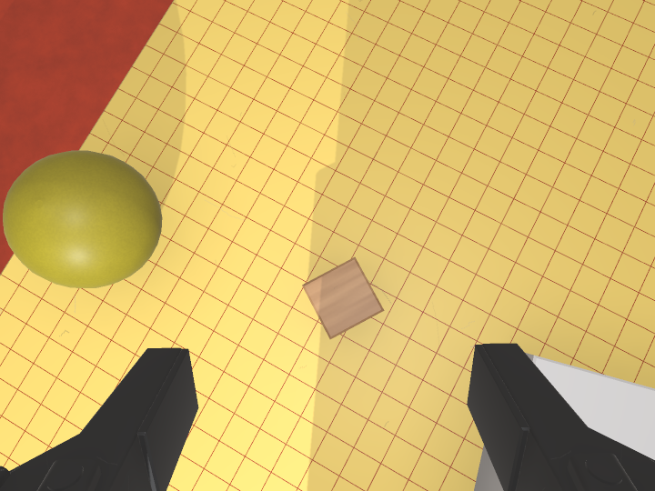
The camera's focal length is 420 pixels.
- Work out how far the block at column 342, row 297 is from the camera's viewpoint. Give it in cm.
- Looks like 16.8 cm.
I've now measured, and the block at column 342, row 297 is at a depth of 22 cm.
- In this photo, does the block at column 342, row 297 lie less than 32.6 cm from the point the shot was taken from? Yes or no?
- Yes
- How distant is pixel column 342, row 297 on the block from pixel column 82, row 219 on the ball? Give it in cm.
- It comes to 13.1 cm.
